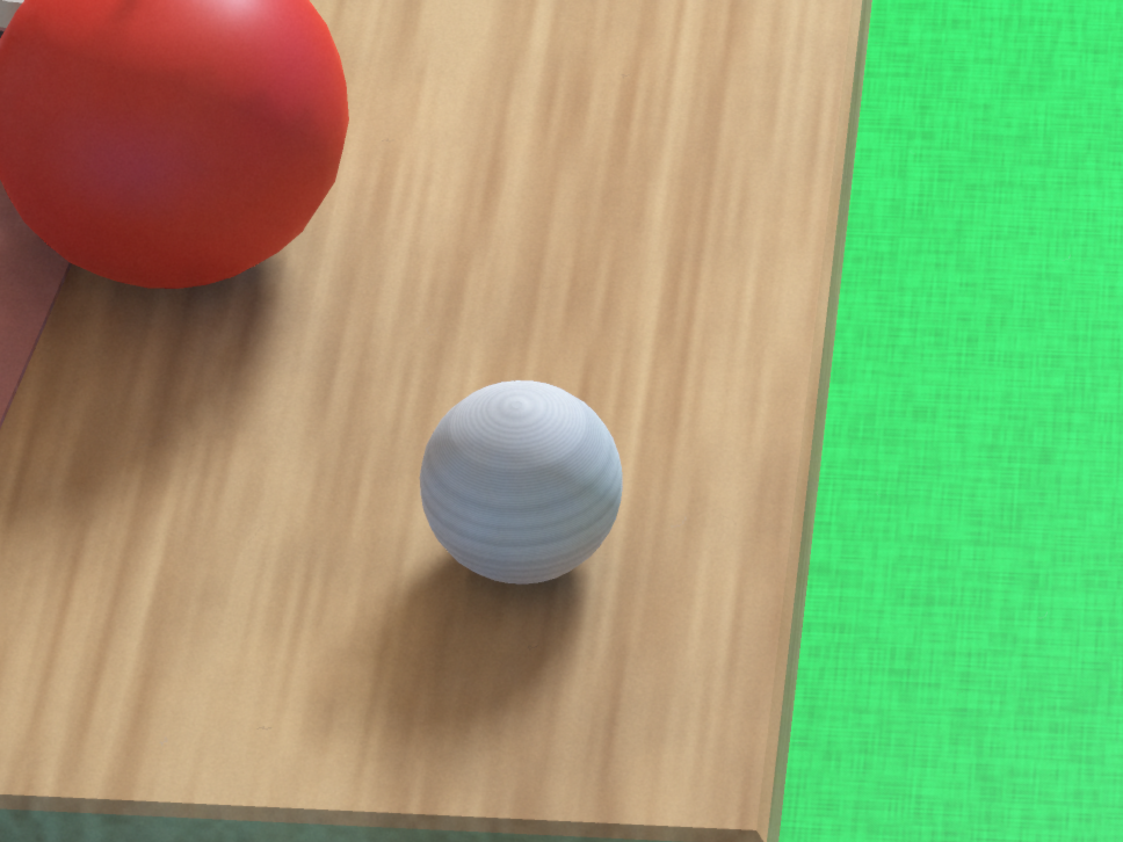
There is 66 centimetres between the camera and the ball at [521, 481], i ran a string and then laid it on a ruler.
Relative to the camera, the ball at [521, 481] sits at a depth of 66 centimetres.
